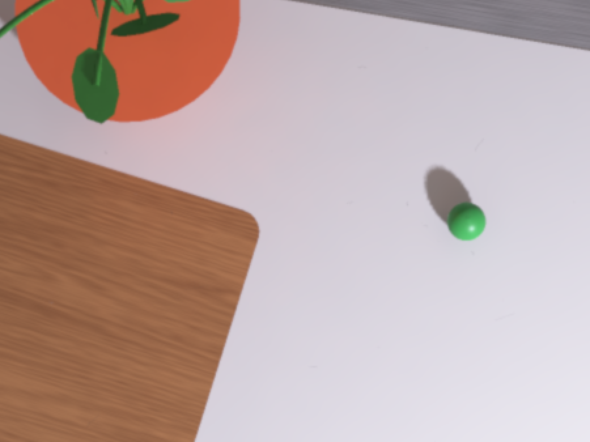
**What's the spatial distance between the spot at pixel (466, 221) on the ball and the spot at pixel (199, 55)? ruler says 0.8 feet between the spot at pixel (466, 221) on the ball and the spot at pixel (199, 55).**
0.8 feet

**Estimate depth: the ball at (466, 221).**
6.2 feet

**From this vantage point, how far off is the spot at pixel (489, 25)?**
9 feet

